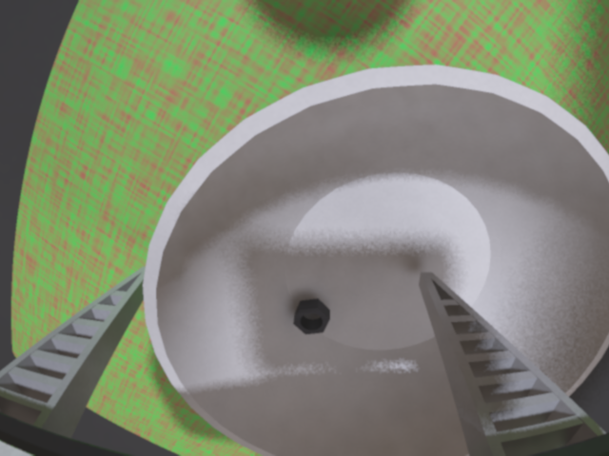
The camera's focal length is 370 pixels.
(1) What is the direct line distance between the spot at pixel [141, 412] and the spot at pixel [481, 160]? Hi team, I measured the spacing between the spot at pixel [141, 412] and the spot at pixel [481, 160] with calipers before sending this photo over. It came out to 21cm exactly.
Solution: 21cm
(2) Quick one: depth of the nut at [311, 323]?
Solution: 12.9cm
